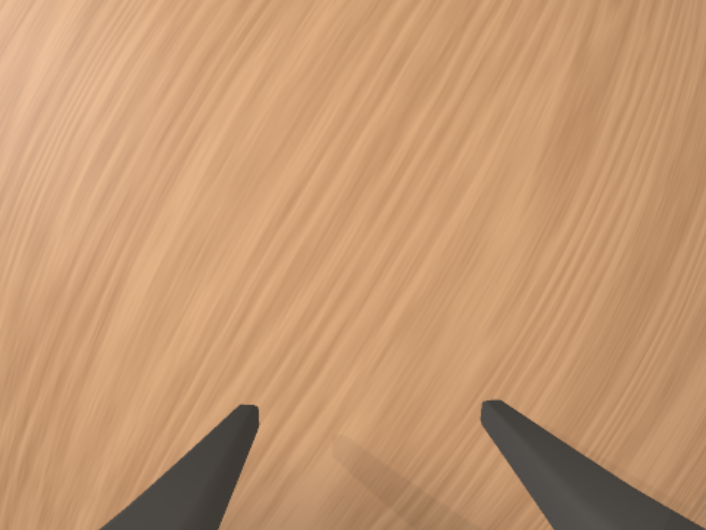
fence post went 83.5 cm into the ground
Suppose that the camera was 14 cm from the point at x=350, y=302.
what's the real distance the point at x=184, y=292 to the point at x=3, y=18 Roughly 14.2 cm
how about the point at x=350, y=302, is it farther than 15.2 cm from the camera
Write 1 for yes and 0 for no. 0
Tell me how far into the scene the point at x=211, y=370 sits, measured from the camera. Roughly 14 cm
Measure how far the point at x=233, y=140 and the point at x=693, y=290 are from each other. Roughly 18.5 cm
